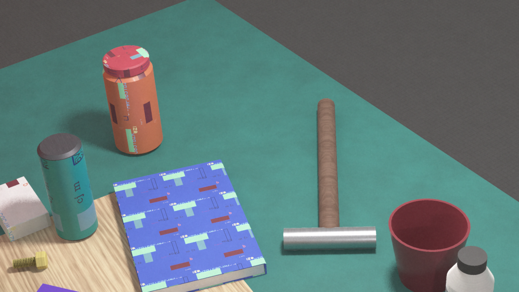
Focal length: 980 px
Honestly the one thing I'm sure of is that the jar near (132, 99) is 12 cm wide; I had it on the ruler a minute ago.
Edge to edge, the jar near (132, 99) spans 12 cm.
